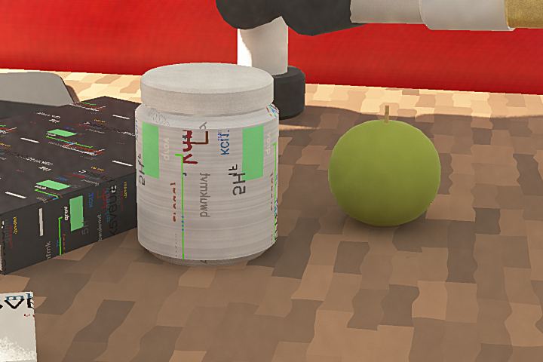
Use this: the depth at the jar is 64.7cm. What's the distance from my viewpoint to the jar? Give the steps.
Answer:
Depth = 64.7 cm, as given
Answer: 64.7 cm
